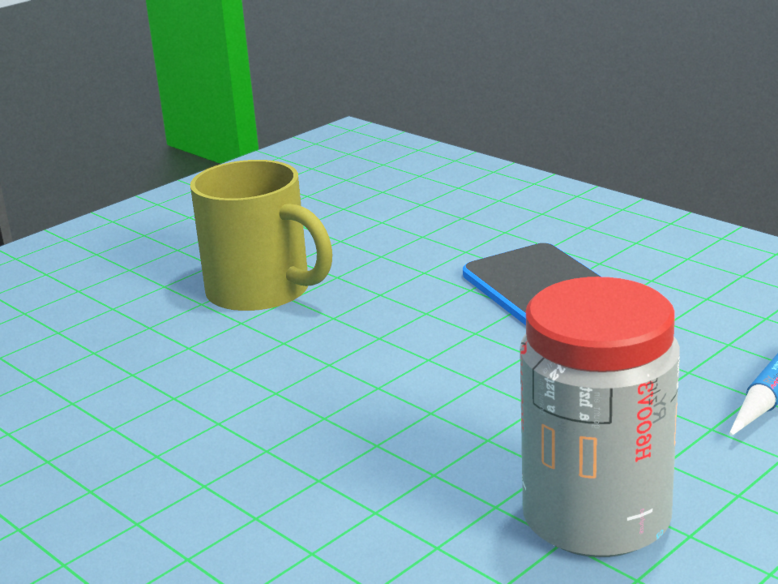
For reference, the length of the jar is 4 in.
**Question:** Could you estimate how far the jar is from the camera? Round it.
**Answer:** around 17 in

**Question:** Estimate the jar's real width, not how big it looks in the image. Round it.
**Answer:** around 2 in

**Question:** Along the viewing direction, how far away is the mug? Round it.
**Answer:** around 25 in

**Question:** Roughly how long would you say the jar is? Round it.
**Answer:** 4 in

